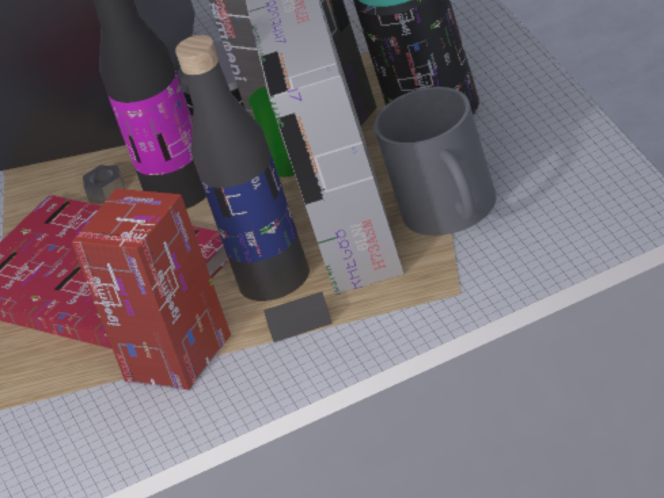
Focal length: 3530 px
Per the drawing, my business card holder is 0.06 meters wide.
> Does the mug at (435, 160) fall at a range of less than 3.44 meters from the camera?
Yes.
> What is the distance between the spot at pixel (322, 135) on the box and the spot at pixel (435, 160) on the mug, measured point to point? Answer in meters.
0.12 meters.
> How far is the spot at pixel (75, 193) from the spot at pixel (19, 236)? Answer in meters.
0.08 meters.
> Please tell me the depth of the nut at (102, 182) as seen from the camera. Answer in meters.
3.05 meters.
